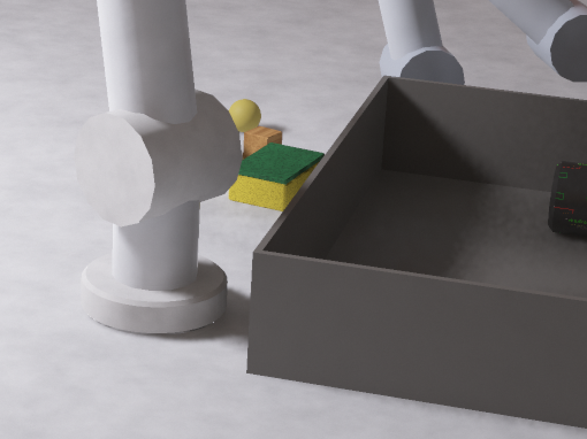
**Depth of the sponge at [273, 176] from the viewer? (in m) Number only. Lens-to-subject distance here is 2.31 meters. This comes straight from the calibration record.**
2.31

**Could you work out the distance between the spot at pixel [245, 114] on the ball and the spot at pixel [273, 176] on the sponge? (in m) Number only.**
0.3

